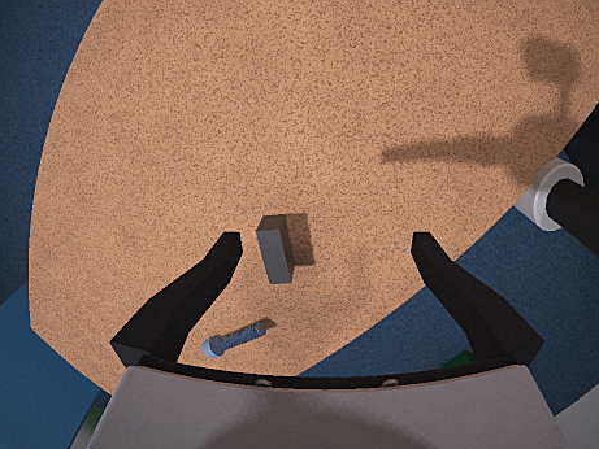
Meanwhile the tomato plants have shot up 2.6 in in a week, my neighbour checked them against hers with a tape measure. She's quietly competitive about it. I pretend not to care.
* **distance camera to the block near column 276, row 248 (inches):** 11.6
